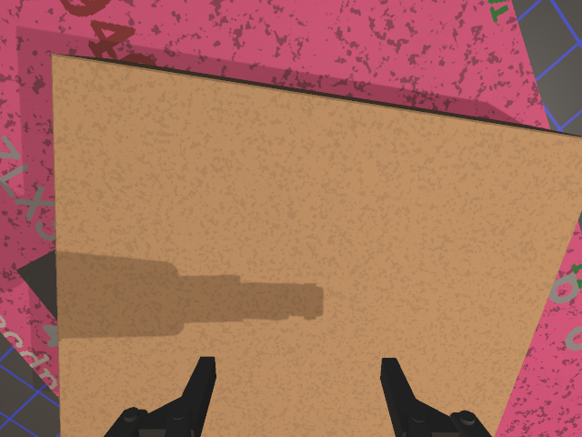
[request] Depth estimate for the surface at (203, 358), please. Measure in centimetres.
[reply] 16.3
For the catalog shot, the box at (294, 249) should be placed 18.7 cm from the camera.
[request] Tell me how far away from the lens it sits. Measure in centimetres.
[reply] 19.4
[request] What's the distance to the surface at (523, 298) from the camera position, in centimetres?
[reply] 20.6
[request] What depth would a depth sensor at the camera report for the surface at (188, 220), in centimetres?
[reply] 18.8
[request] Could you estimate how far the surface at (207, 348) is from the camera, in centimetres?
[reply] 20.9
